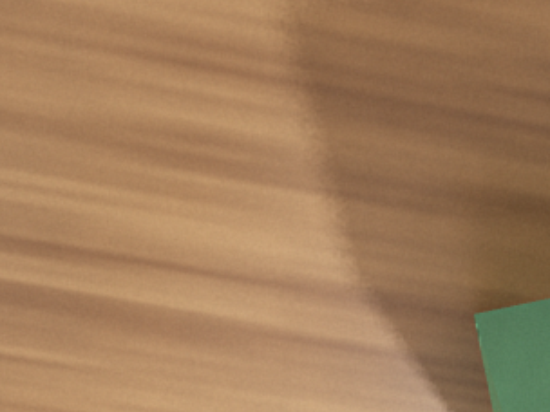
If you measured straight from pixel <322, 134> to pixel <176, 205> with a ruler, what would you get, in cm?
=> About 2.8 cm.
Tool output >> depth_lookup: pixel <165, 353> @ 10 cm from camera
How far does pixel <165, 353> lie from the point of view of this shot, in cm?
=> That's 10 cm.
